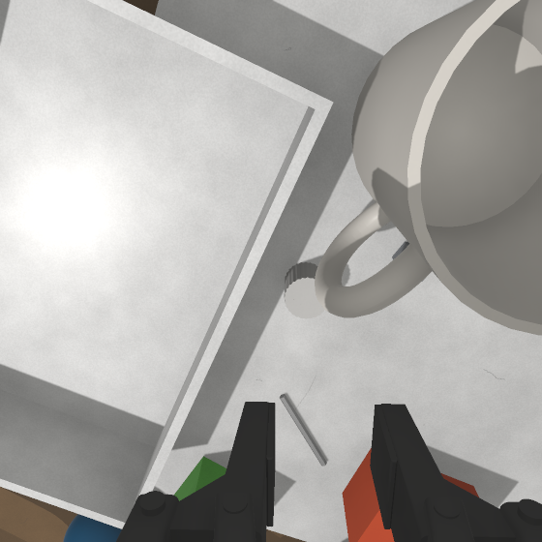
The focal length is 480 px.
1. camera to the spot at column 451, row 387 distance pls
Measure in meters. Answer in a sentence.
That's 0.252 m.
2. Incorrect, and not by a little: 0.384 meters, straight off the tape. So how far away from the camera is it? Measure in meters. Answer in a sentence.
You said it's 0.384 m.
